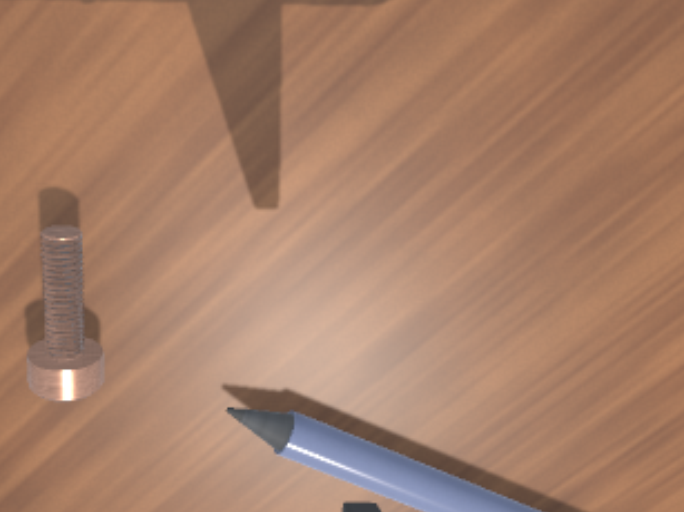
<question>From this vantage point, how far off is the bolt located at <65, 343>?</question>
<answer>0.134 meters</answer>
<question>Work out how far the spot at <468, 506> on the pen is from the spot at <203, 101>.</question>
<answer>0.107 meters</answer>
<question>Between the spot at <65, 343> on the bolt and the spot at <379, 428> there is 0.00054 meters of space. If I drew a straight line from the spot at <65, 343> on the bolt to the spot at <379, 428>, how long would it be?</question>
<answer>About 0.074 meters, going by the photo. Is 0.00054 meters a typo?</answer>
